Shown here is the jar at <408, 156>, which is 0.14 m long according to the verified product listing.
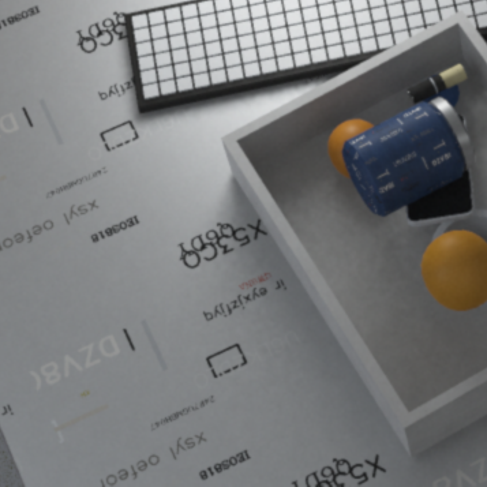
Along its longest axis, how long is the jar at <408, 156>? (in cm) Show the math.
Actual size = 14.0 cm (given)
There's nothing to calculate: the length is 14.0 cm.
